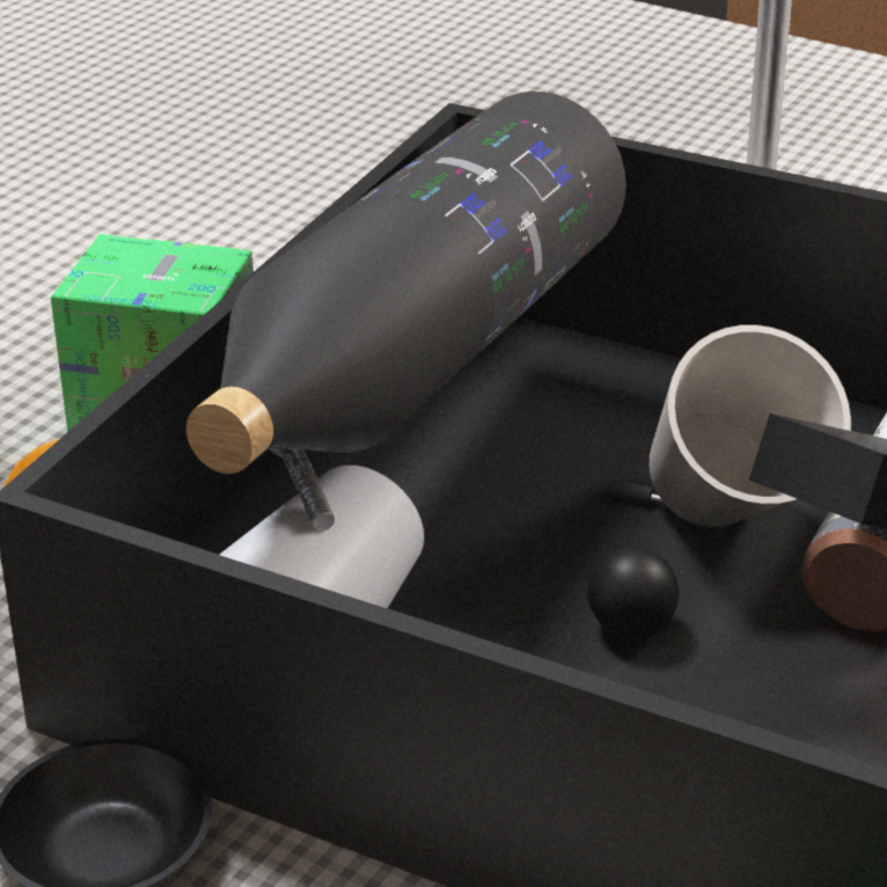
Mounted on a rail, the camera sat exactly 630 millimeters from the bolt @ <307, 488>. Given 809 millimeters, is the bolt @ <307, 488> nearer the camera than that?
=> yes
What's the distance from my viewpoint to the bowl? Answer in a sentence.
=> The depth is 597 millimeters.
